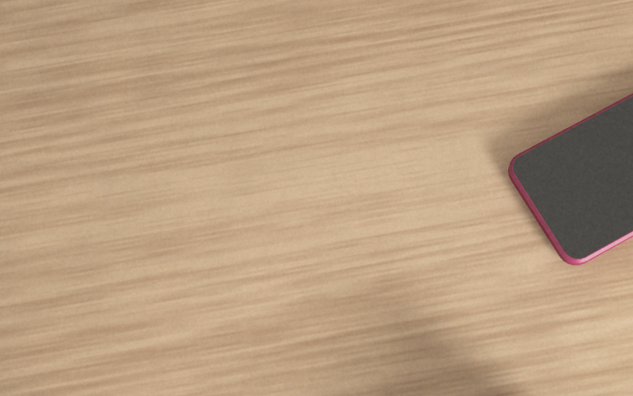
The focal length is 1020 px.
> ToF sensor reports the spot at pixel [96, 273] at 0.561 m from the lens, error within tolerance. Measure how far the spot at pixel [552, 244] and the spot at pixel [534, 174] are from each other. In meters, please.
0.04 m
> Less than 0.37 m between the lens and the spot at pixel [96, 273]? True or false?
False
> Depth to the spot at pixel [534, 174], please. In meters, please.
0.552 m
